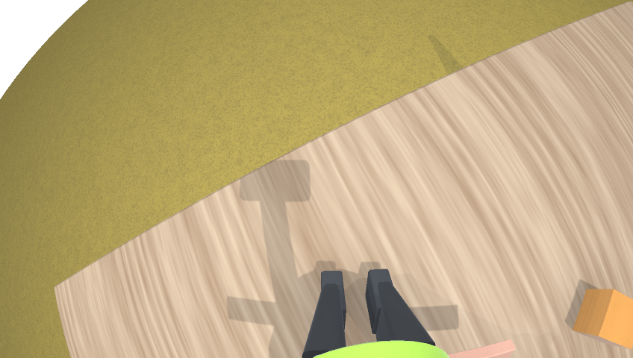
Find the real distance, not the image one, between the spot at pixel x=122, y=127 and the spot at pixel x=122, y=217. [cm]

59.2 centimetres

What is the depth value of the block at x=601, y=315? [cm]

8.7 centimetres

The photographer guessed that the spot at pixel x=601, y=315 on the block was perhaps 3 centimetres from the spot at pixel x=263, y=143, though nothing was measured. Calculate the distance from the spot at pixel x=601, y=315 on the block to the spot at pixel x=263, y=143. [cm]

124.8 centimetres

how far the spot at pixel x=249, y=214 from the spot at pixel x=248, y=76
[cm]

138.1 centimetres

